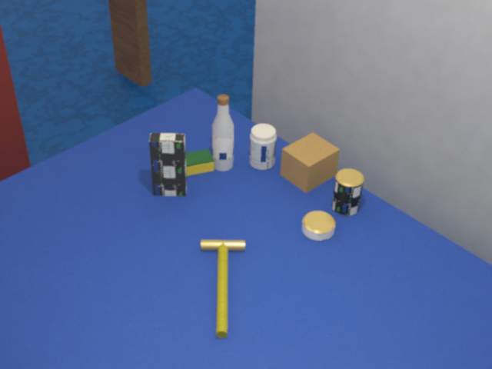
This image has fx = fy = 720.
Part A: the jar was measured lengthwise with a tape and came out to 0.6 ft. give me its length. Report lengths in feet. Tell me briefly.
Based on your figure, 0.6 ft.
